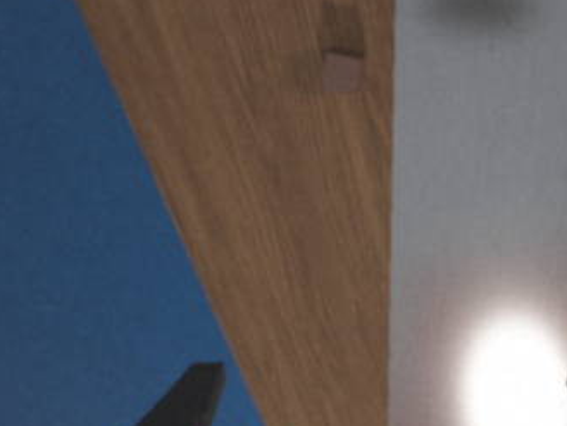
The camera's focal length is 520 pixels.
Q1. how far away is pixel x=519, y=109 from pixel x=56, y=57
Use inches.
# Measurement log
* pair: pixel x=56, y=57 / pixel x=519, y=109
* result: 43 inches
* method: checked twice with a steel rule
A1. 43 inches

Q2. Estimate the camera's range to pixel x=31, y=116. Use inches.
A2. Around 51.1 inches

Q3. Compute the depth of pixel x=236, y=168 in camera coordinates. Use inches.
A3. Around 17.4 inches

